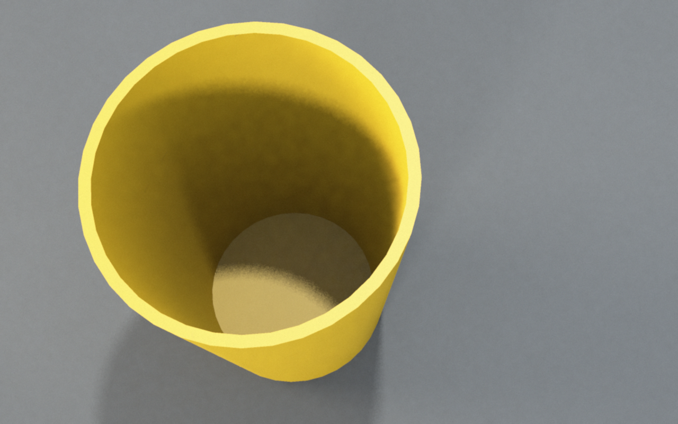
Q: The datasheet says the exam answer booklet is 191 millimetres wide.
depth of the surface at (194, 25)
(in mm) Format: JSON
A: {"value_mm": 428}
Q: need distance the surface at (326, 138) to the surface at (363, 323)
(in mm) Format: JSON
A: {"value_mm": 55}
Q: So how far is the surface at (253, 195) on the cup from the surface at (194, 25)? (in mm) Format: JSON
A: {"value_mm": 77}
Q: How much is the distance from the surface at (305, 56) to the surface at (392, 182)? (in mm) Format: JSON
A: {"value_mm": 39}
